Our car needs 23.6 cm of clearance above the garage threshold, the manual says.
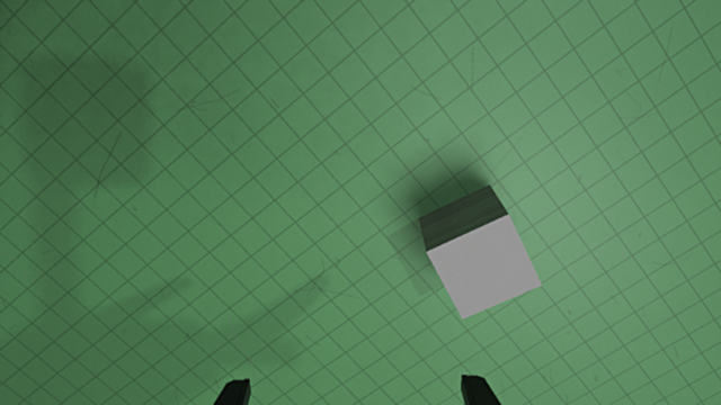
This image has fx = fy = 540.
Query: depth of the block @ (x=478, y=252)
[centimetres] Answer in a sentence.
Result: Relative to the camera, the block @ (x=478, y=252) sits at a depth of 19.3 cm.
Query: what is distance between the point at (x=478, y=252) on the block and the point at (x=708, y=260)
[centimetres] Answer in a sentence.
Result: The vector from the point at (x=478, y=252) on the block to the point at (x=708, y=260) has a length of 11.1 cm.
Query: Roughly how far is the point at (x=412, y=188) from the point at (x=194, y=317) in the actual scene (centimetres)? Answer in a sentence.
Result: The point at (x=412, y=188) and the point at (x=194, y=317) are 11.4 cm apart.
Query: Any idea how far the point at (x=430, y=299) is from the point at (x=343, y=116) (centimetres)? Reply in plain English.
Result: Straight-line distance, the point at (x=430, y=299) to the point at (x=343, y=116): 8.9 cm.
